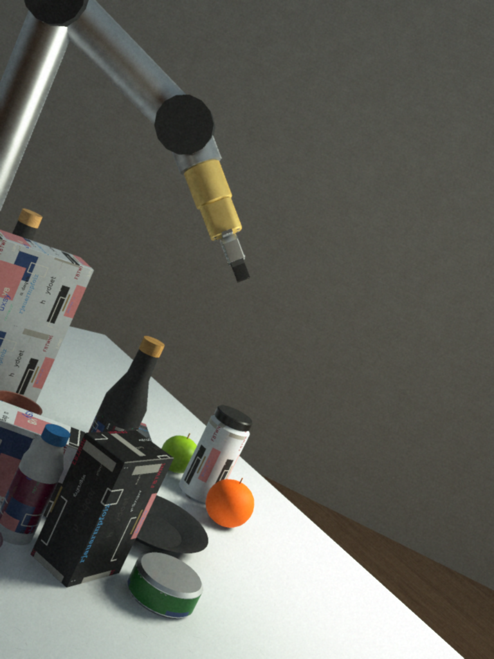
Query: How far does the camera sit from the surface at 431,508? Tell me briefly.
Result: The camera is 3532 mm from the surface at 431,508.
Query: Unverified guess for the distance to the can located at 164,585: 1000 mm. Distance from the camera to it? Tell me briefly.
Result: Somewhere near 946 mm.
